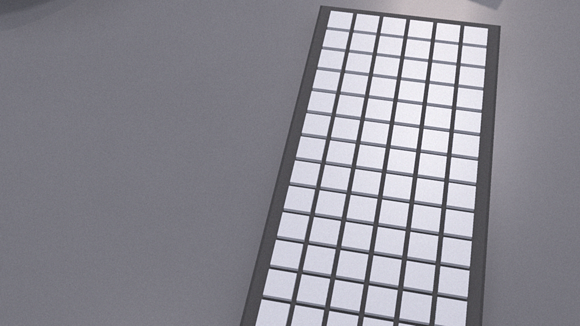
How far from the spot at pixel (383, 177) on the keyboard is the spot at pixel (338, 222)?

The 3D distance between the spot at pixel (383, 177) on the keyboard and the spot at pixel (338, 222) comes to 4.4 cm.

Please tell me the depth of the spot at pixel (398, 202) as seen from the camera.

The range from the camera to the spot at pixel (398, 202) is 44.8 cm.

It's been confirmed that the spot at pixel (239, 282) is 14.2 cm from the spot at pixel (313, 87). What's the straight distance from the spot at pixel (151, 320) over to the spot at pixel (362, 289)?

The distance from the spot at pixel (151, 320) to the spot at pixel (362, 289) is 12.2 cm.

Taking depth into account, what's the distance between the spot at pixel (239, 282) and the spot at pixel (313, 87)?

The straight-line distance between the spot at pixel (239, 282) and the spot at pixel (313, 87) is 14.2 cm.

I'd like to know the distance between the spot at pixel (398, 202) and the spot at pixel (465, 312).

Measured point to point, the spot at pixel (398, 202) and the spot at pixel (465, 312) are 7.7 cm apart.

